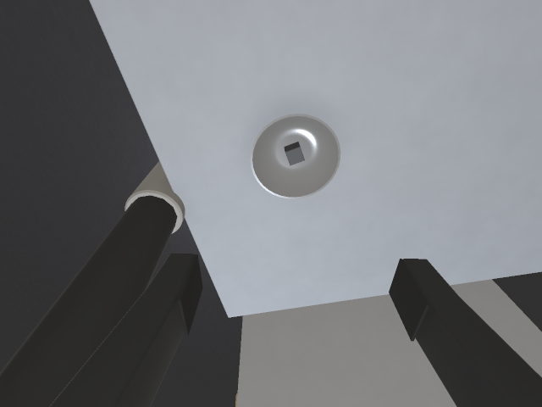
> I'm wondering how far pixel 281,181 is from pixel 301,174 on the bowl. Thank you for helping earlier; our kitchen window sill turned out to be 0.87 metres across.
Around 0.03 metres.
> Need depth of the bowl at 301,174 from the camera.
Around 0.42 metres.
